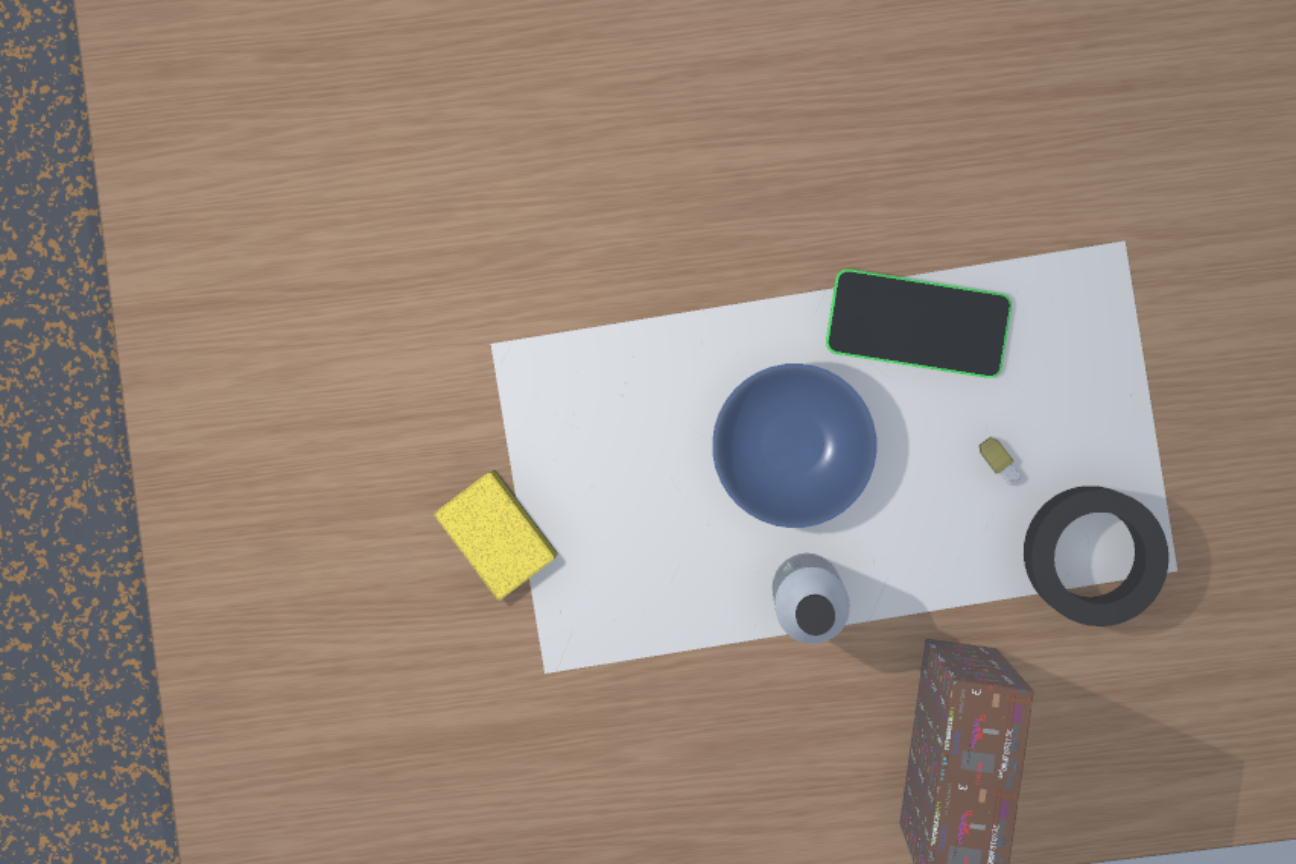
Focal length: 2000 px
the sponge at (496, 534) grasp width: 0.06 meters
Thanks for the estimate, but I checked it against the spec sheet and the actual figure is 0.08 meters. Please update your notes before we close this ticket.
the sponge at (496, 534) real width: 0.08 meters
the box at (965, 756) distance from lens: 1.92 meters
